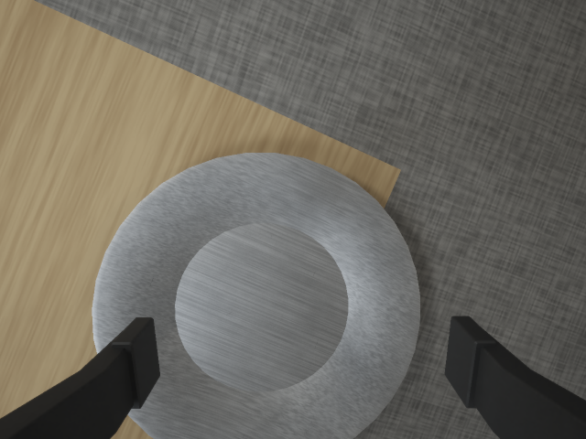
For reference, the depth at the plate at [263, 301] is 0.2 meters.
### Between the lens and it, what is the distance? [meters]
0.2 meters.

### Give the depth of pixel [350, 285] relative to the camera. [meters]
0.2 meters.

